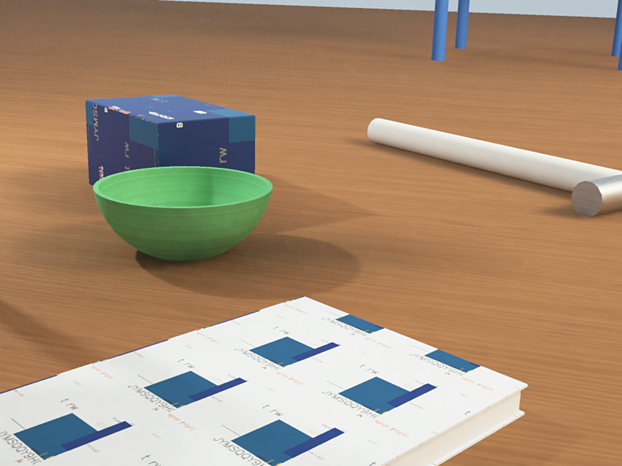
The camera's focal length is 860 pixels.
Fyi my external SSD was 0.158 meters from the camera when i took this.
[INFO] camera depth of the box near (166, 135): 0.578 meters
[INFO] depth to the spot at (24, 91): 1.188 meters
